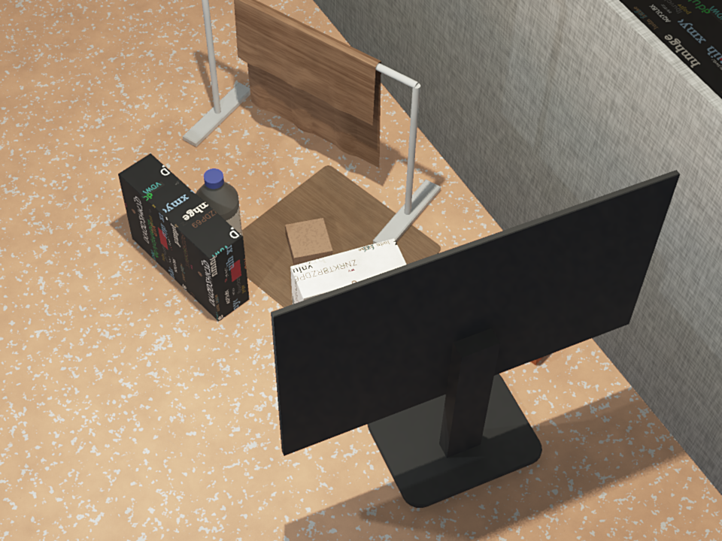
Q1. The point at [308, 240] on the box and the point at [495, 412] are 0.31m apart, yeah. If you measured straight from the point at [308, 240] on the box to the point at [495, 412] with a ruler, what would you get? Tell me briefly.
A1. The stated value is 0.31m.

